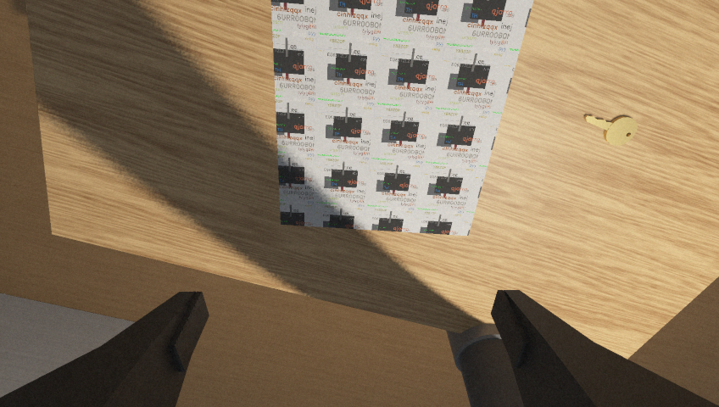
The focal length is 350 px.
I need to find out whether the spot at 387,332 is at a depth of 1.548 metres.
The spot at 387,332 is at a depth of 1.696 metres.
